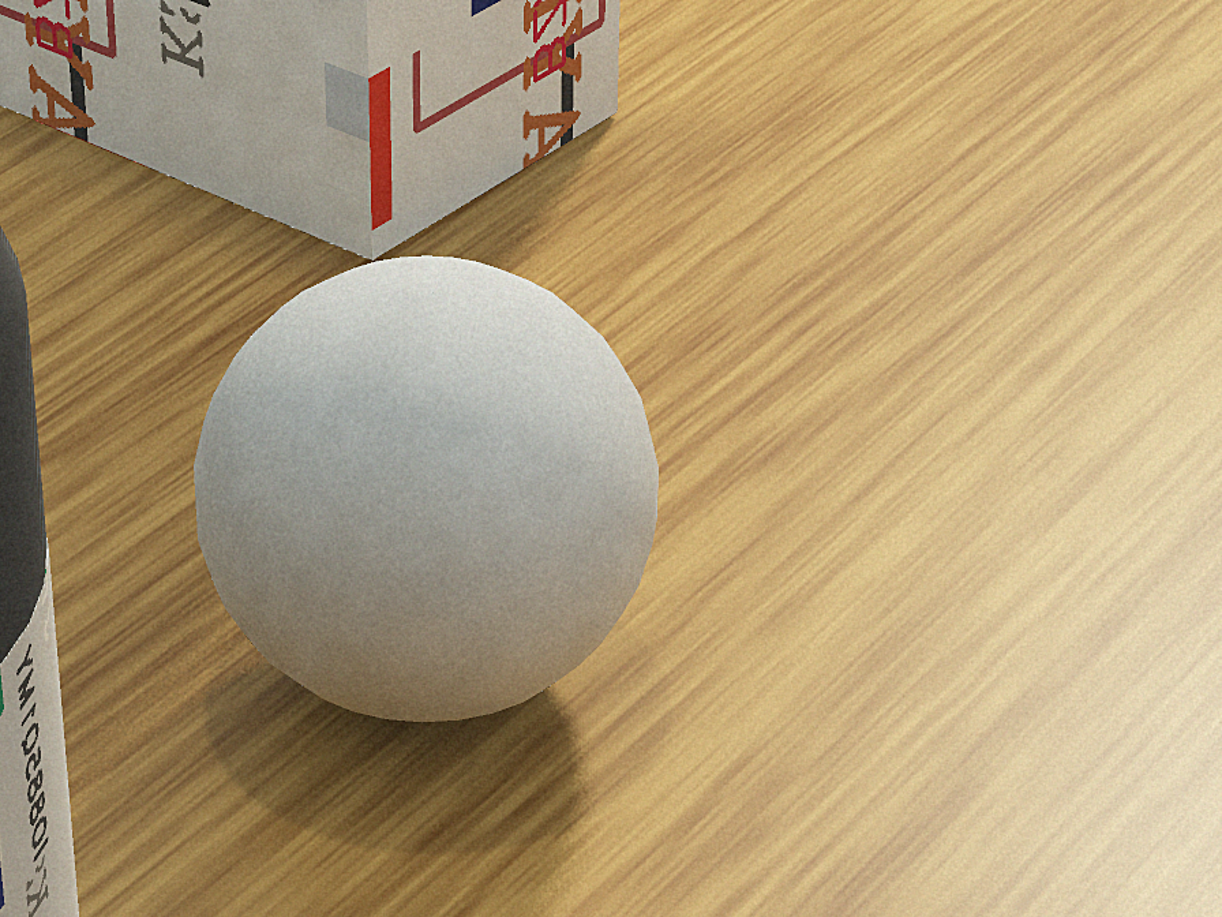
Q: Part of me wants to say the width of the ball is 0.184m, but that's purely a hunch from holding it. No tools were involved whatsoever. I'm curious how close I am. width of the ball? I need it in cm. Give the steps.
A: Depth ~ 43.7 cm
Edge pixels: (195, 489), (658, 489)
Size in the image = 658 - 195 = 463 px
Focal length ~ 3660 px
Physical size = depth * size in the image / focal length = 43.7 * 463 / 3660 = 5.5 cm
